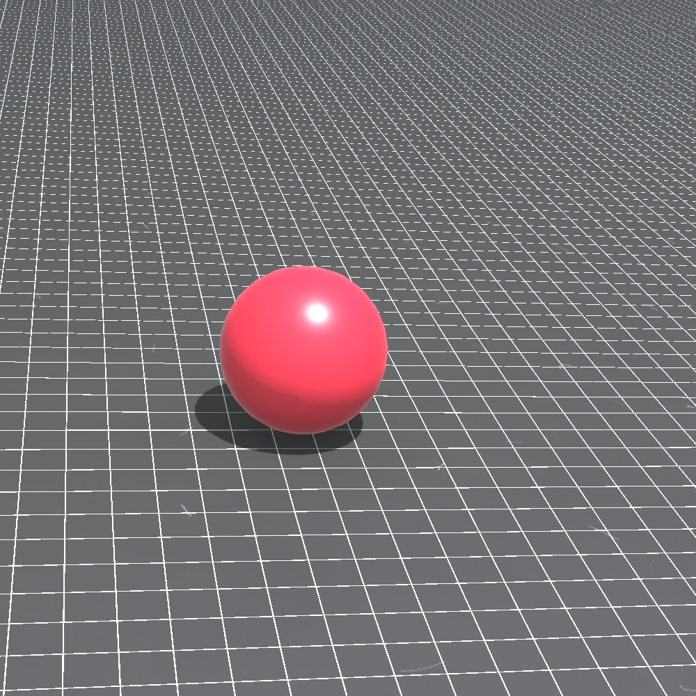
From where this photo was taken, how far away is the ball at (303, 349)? 43.1 centimetres
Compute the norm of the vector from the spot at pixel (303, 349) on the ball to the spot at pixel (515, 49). 80.2 centimetres
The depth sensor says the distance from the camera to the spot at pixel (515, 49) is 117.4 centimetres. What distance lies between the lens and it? 117.4 centimetres
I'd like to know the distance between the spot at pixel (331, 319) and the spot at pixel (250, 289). 3.2 centimetres
